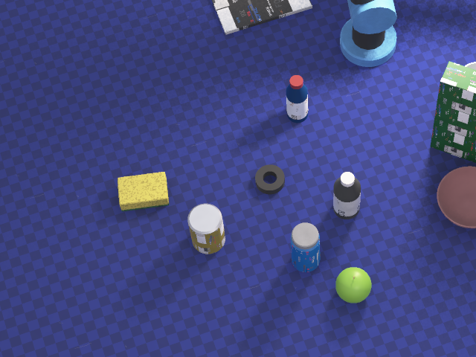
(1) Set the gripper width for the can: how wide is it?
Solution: approximately 0.07m
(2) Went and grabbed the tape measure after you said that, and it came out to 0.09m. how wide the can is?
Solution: 0.09m
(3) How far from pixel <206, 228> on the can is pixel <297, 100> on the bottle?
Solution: approximately 0.48m
